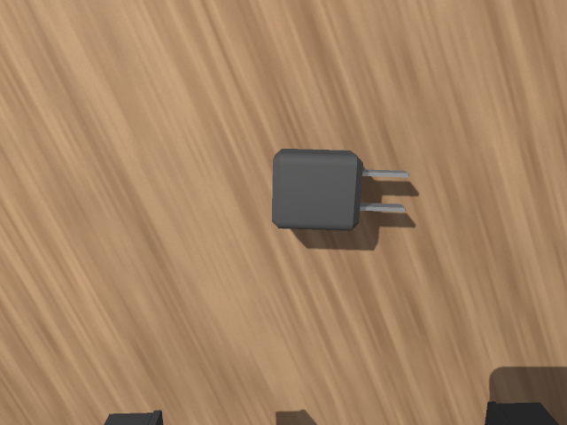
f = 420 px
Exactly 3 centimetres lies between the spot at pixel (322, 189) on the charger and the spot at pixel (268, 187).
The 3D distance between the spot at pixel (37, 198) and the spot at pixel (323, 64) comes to 13 centimetres.
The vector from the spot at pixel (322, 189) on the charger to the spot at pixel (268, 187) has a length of 3 centimetres.
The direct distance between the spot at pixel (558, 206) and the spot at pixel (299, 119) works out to 11 centimetres.
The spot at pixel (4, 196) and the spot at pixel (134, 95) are 7 centimetres apart.
